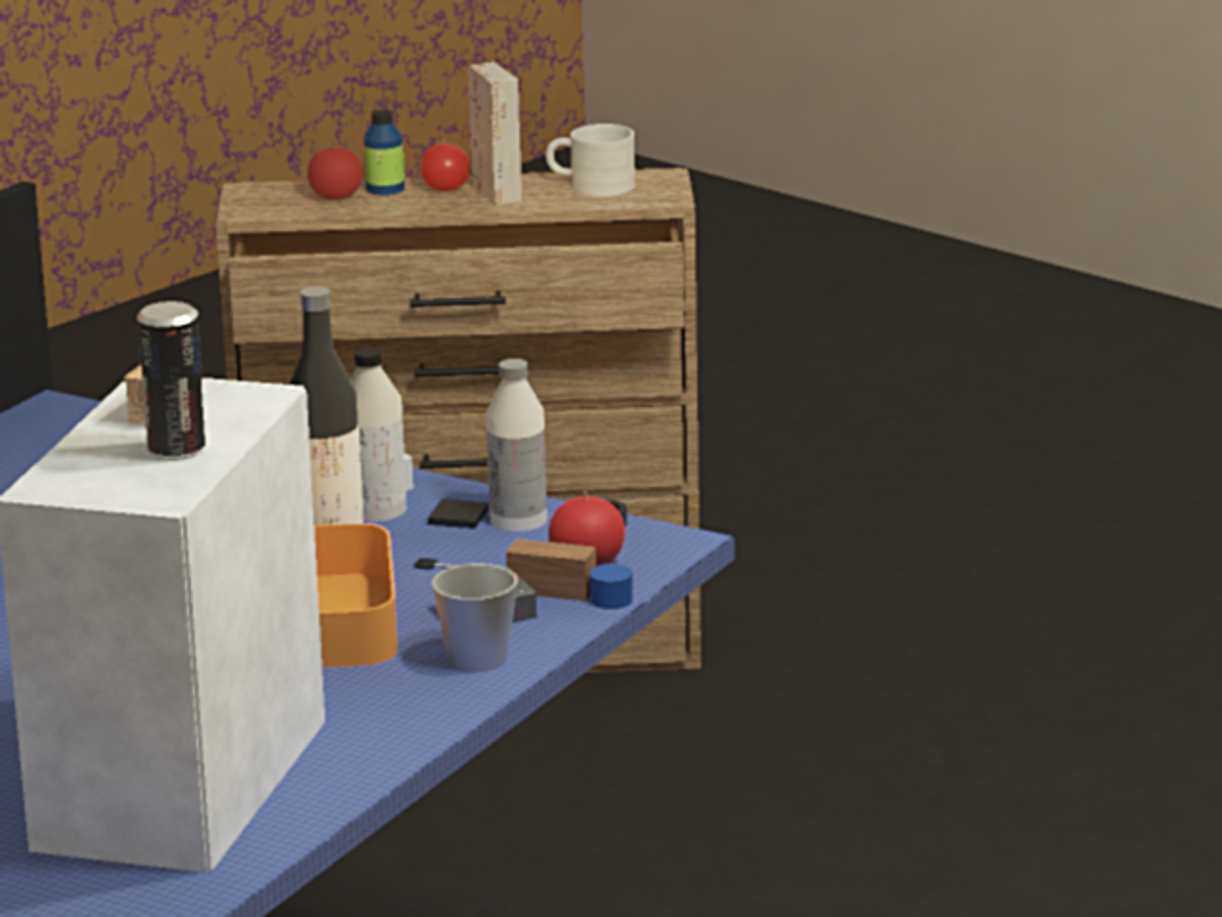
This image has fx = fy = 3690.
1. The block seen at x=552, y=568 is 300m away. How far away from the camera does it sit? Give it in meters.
I think there's been a mix-up: it looks like 3.8m, not 300m.
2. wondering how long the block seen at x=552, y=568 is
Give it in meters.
Approx. 0.1m.
